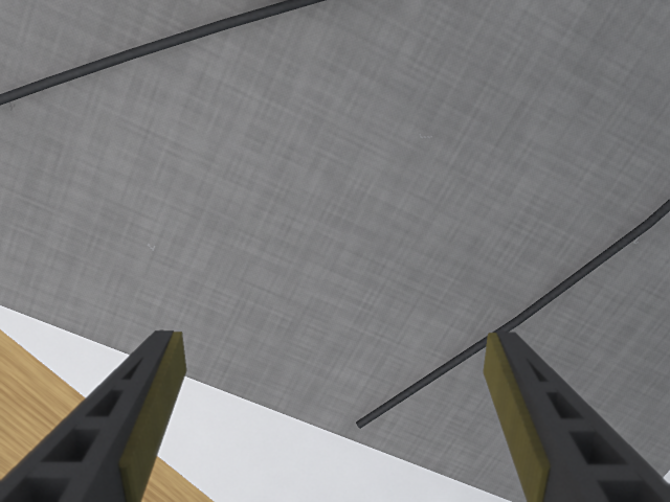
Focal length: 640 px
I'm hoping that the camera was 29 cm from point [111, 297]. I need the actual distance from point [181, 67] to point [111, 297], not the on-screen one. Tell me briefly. Just about 10.2 cm.
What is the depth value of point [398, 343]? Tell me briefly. 27.9 cm from the camera.
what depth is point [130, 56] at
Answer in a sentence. It's roughly 22.6 cm from the lens.
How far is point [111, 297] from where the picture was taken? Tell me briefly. Close to 26.9 cm.
